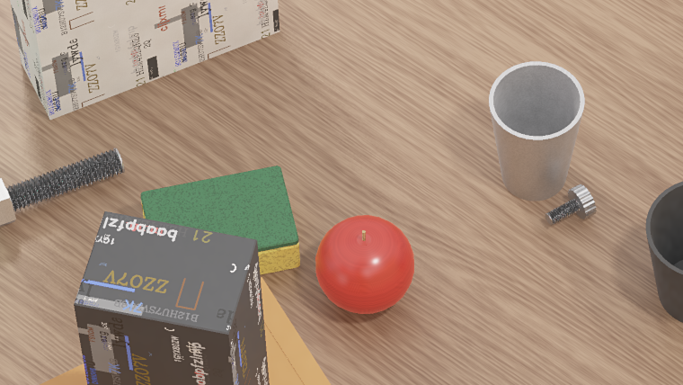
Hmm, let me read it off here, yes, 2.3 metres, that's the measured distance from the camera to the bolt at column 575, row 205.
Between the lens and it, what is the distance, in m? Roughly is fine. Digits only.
2.3
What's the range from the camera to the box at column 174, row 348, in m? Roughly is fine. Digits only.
1.8
